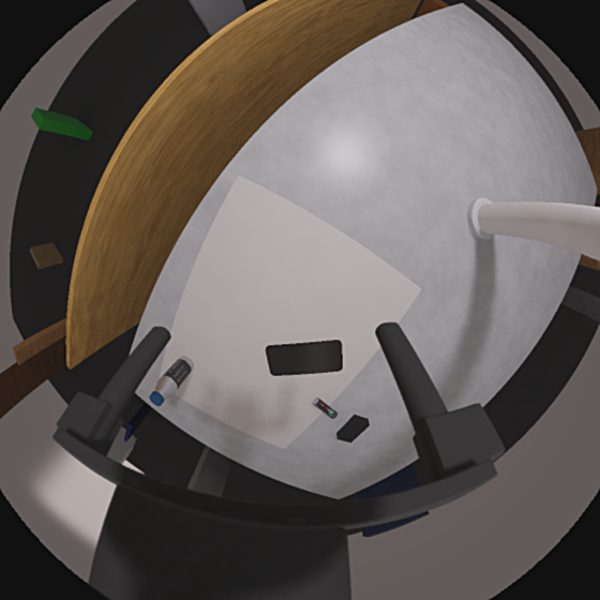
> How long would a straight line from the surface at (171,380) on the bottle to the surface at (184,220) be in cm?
50.4cm
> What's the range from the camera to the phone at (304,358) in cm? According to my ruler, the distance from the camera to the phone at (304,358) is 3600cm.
3600cm can't be right. It looks like about 44.2cm.
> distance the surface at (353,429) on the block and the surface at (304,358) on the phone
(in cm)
24.4cm
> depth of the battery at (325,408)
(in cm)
46.8cm
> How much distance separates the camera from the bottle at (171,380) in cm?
38.4cm
